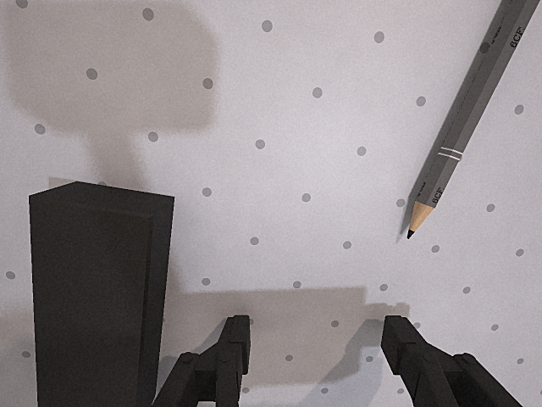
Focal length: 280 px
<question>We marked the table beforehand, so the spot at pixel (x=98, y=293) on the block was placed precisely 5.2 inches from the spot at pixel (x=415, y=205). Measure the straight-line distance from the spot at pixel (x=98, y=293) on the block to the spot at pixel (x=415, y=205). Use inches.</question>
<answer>5.2 inches.</answer>
